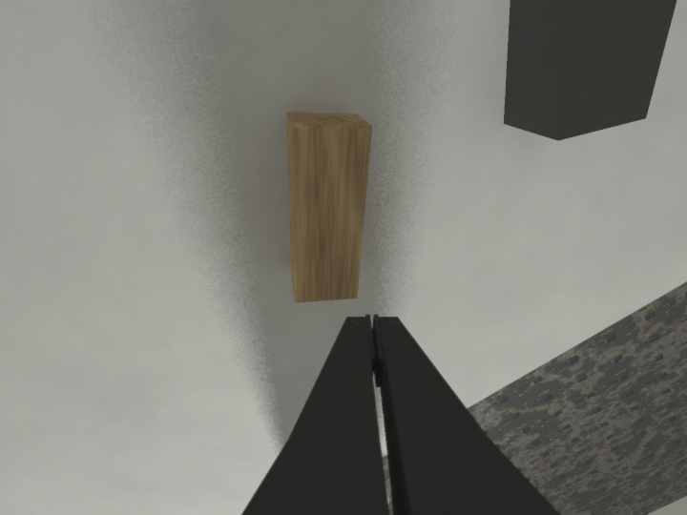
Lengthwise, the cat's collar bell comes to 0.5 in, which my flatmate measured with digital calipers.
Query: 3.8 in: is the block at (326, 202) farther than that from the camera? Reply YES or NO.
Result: YES
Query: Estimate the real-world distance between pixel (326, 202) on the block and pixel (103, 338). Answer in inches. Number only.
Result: 5.9
